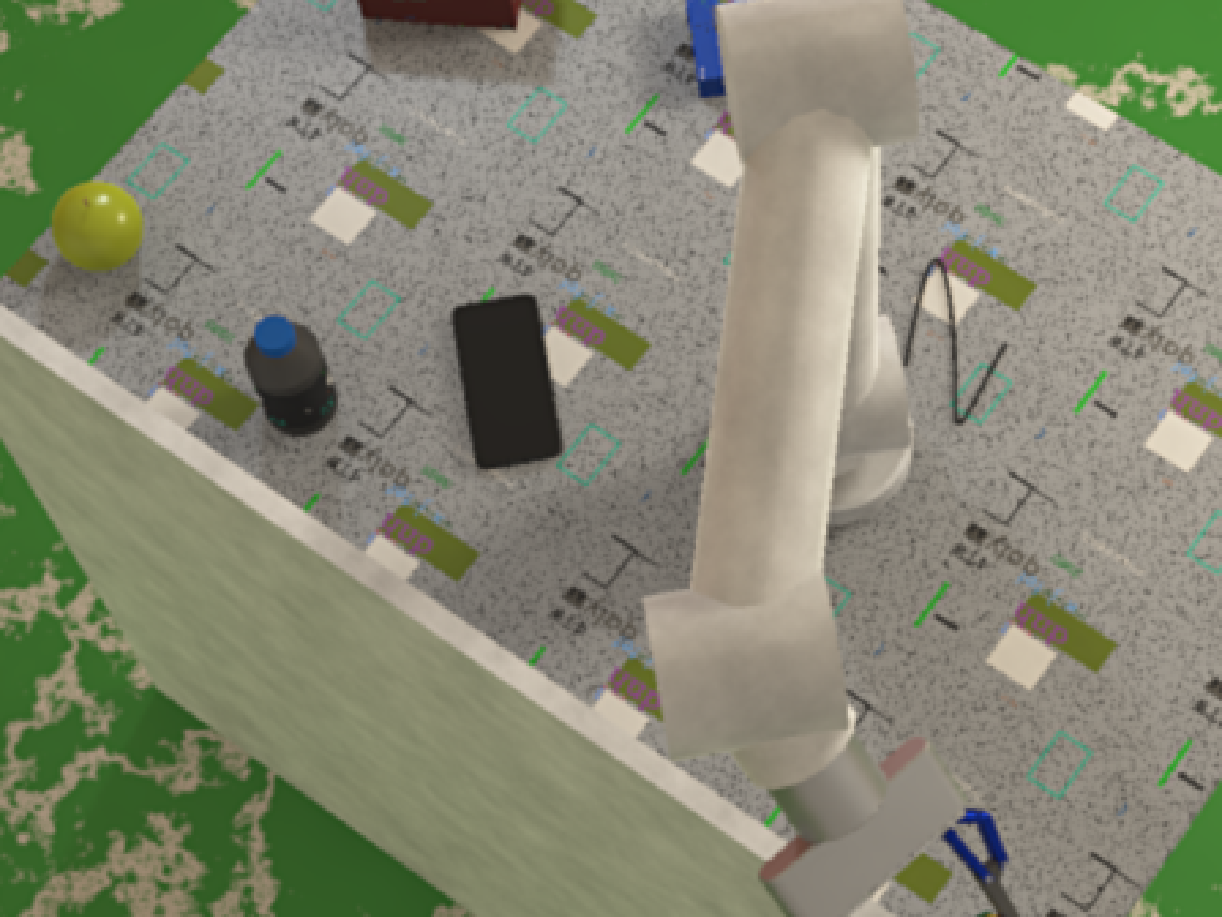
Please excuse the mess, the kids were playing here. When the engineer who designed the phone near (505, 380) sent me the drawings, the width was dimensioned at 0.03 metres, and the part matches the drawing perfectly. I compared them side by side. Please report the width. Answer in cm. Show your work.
True size ≈ 3.0 cm (your figure)
No estimate is needed, so the answer is 3.0 cm.
